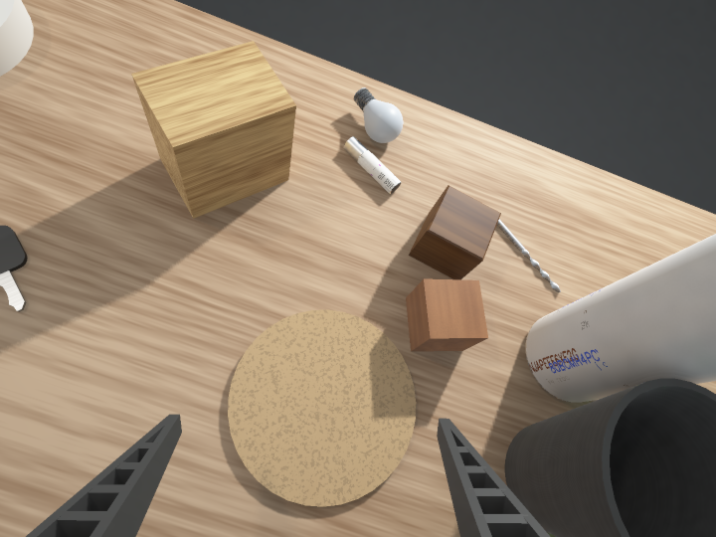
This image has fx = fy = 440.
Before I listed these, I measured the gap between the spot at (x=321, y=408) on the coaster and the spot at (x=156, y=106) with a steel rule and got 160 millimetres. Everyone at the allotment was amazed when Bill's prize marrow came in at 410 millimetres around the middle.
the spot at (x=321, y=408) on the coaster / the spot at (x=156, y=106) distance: 160 millimetres
